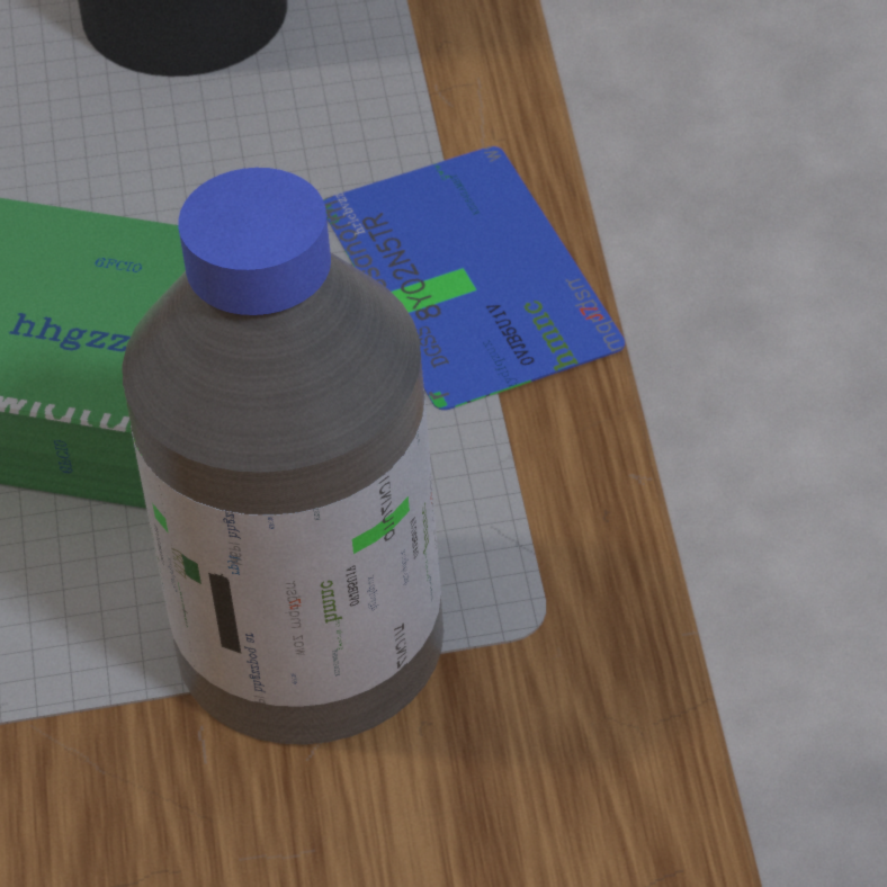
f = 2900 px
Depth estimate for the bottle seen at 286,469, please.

60.1cm.

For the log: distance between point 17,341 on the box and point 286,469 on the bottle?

14.5cm.

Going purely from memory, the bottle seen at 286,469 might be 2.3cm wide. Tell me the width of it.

6.2cm.

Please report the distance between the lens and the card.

77.4cm.

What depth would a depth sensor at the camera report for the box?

71.7cm.

